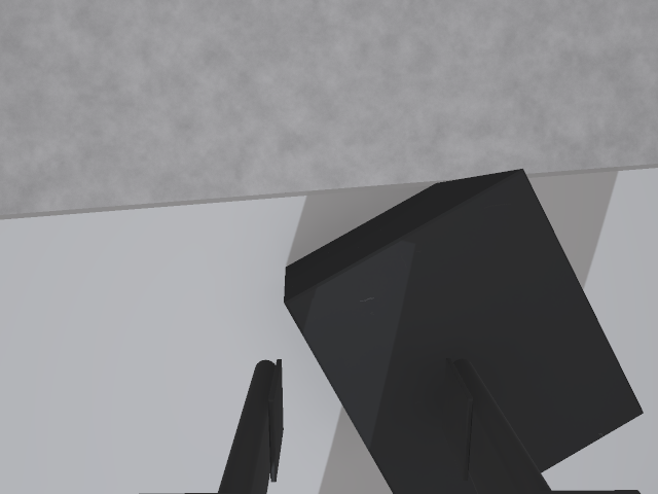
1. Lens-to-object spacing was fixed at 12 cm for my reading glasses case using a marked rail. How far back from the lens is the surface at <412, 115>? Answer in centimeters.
115.7 cm from the camera.
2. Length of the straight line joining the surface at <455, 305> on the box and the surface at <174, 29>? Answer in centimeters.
Roughly 114.7 cm.
